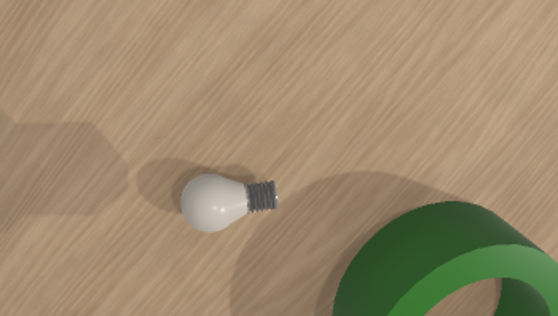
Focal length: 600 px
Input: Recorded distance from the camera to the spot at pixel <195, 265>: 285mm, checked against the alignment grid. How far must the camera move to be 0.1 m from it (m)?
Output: 0.185 m.
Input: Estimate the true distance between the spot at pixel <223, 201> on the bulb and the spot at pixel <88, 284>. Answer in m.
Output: 0.084 m.
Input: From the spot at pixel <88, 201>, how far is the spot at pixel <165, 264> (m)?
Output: 0.048 m.
